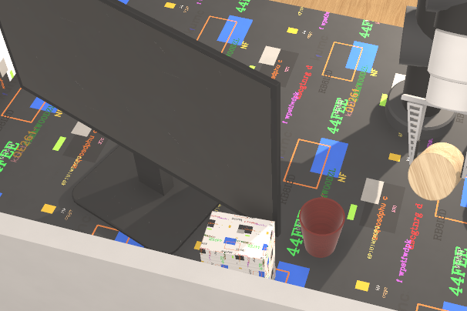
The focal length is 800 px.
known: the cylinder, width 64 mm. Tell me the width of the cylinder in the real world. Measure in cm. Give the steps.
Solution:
Real span = 6.4 cm (given)
There's nothing to calculate: the width is 6.4 cm.
